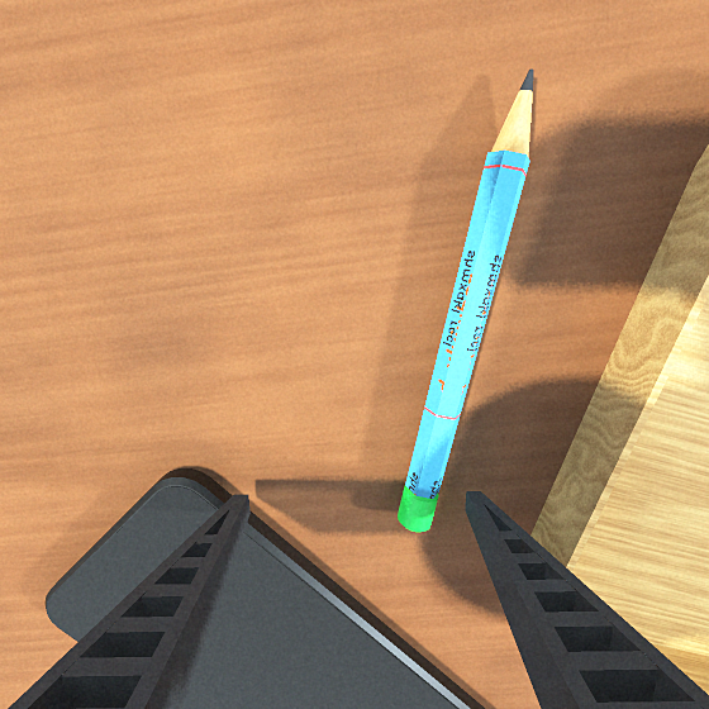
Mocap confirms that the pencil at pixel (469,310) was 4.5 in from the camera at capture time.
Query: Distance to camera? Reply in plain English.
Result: The answer is 4.5 in.
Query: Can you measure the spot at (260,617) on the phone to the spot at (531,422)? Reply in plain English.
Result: I get 4.8 in.
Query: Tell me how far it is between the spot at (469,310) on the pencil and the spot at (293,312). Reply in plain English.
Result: It comes to 2.2 in.
